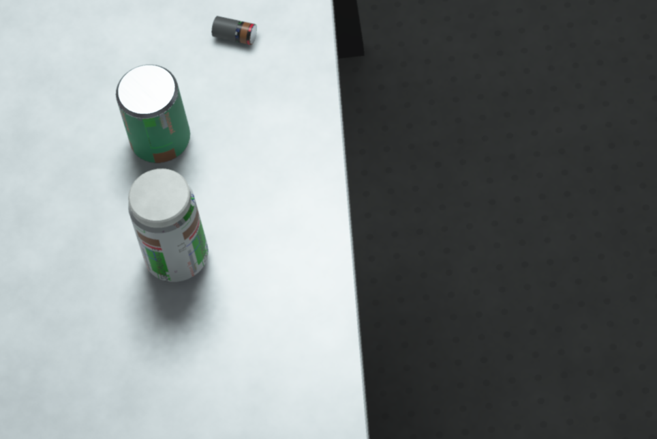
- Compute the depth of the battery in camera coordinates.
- About 3.29 m.
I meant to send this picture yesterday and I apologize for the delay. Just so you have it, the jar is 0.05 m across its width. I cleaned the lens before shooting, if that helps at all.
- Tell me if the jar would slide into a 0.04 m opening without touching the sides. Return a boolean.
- False
